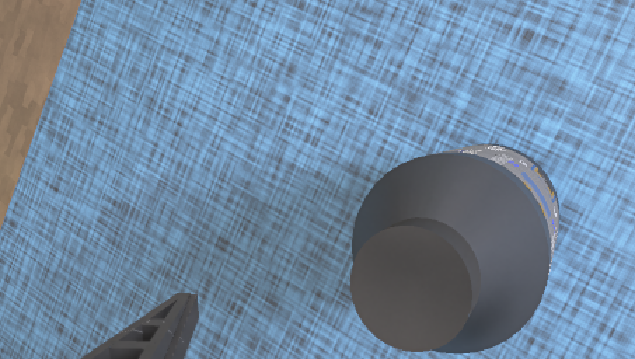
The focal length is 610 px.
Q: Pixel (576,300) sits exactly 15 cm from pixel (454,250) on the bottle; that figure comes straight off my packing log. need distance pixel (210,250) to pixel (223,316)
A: about 3.6 cm
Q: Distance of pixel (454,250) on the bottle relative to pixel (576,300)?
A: 15 cm
